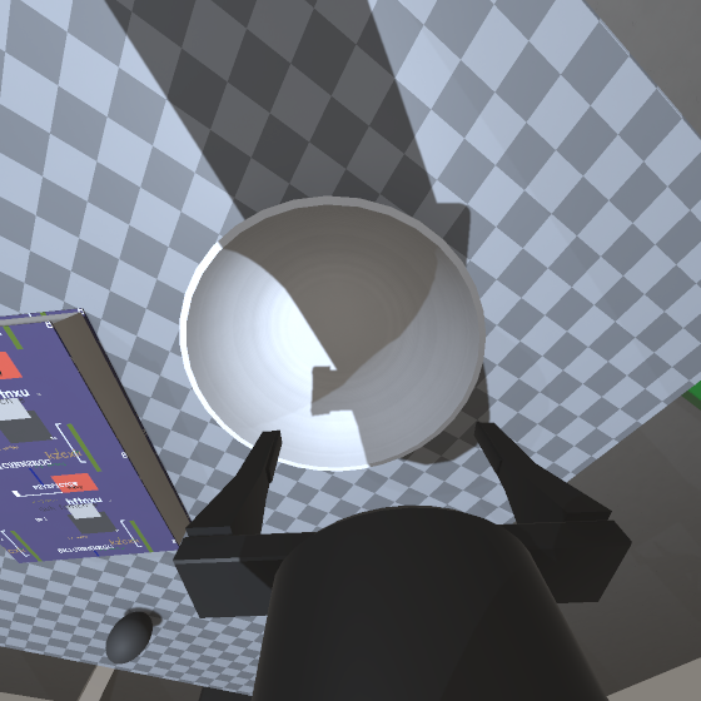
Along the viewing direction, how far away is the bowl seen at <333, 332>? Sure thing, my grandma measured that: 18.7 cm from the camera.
18.7 cm
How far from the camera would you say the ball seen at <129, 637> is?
about 30.4 cm
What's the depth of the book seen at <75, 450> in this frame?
about 20 cm
